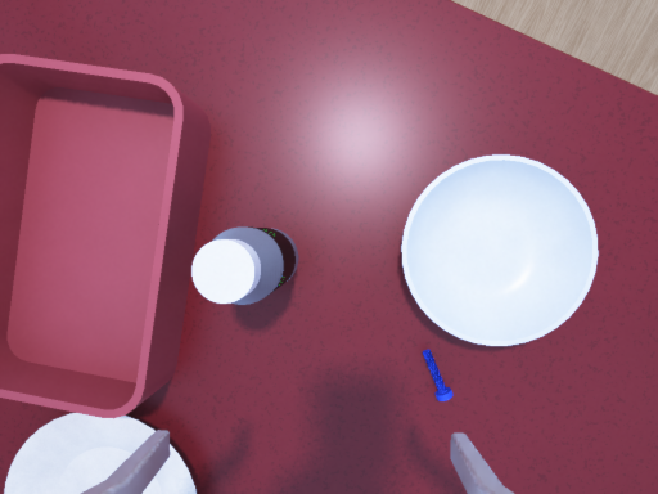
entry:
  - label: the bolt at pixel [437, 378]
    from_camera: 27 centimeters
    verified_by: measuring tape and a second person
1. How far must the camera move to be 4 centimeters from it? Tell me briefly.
That comes to 23 centimeters.
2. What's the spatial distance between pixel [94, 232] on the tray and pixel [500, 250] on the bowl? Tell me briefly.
I get 28 centimeters.
